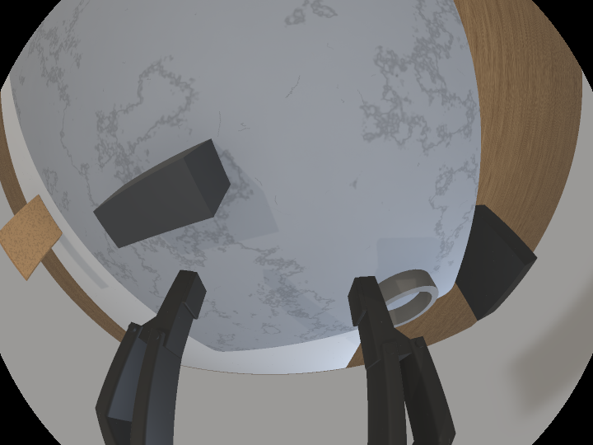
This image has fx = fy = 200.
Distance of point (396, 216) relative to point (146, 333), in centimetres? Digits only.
17.9

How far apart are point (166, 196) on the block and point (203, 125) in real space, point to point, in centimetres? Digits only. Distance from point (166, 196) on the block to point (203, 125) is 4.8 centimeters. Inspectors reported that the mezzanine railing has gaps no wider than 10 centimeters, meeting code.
4.8

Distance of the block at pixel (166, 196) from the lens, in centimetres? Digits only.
8.4

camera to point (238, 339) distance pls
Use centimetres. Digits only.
26.4

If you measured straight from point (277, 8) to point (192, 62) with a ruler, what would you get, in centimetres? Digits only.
5.6

